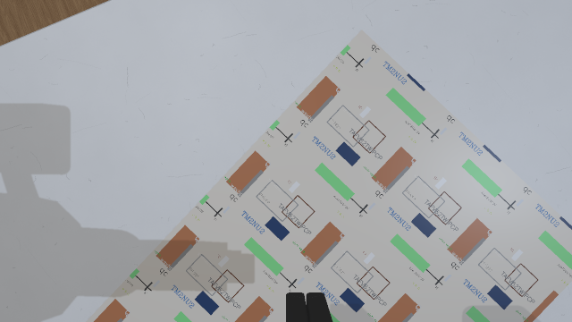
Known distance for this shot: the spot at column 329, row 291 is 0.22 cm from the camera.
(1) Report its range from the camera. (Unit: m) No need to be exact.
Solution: That 0.22 cm doesn't fit this picture. I'd estimate 0.22 meters.
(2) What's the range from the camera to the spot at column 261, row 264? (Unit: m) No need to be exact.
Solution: ~0.22 meters
